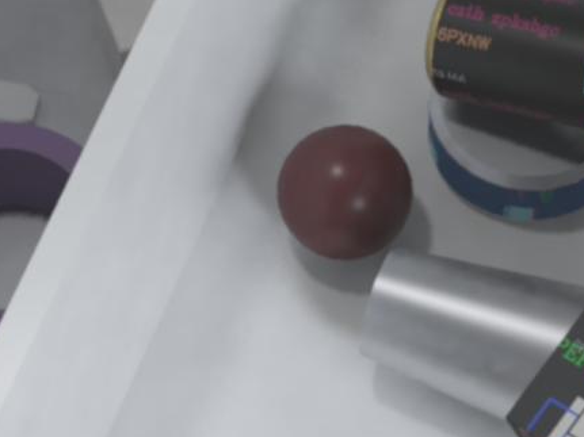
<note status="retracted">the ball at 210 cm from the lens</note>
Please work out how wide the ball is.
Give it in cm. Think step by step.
Distance from the camera ≈ 154.6 cm
Opposite edges: (278, 192), (412, 192)
Size in pixels = 412 - 278 = 134 px
Focal length ≈ 3740 px
Real size = distance from the camera · size in pixels / focal length = 154.6 · 134 / 3740 = 5.5 cm
